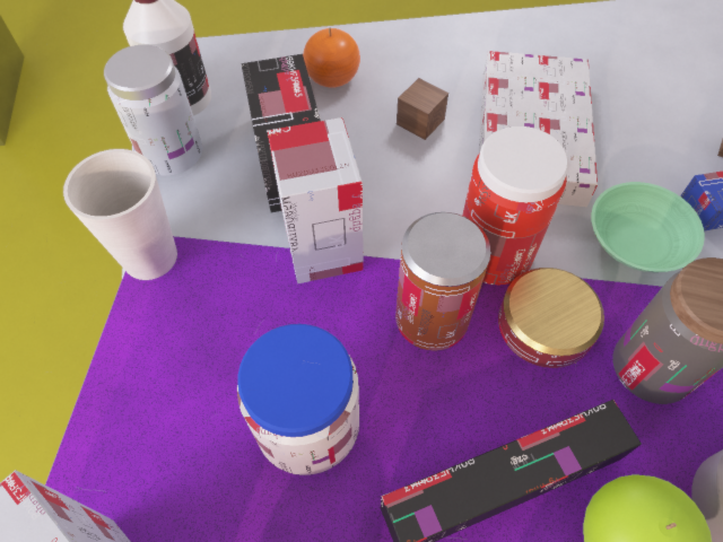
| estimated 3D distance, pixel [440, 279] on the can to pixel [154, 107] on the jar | 12.4 in |
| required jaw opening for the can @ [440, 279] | 2.4 in |
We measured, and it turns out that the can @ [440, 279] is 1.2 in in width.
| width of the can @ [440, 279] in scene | 1.2 in |
